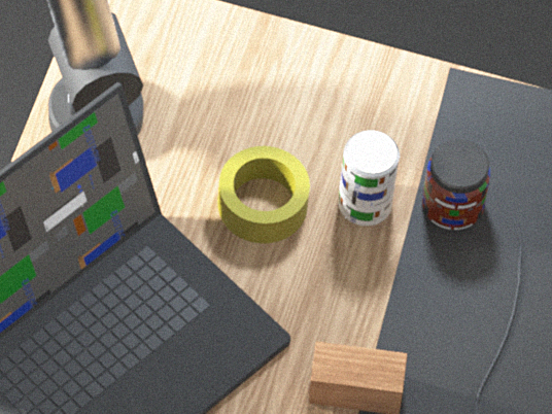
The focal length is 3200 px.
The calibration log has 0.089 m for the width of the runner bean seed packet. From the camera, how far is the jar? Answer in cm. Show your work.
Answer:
Actual size ~ 7.5 cm
Endpoints: (425, 179), (487, 189)
Size in the image = sqrt((487 - 425)**2 + (189 - 179)**2) = 63 px
Depth = focal length * actual size / size in the image = 3200 * 7.5 / 63 = 381.0 cm
